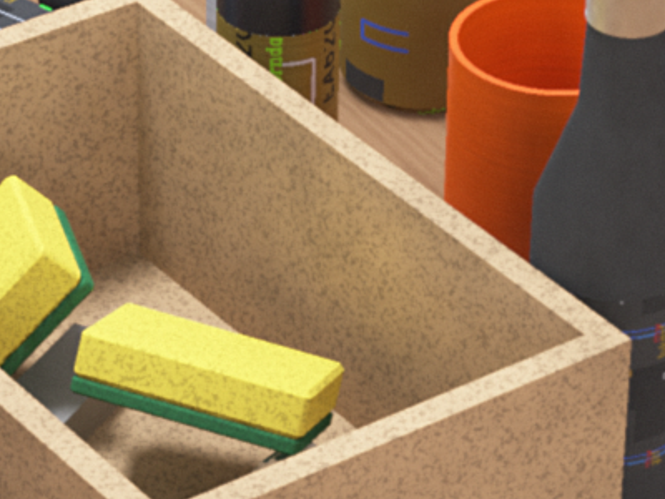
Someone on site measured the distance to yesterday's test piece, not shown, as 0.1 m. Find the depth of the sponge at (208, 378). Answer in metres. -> Approx. 1.61 m
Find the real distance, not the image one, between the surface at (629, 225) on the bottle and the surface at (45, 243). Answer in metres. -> Approx. 0.23 m
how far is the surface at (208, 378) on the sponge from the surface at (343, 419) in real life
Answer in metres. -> Approx. 0.11 m
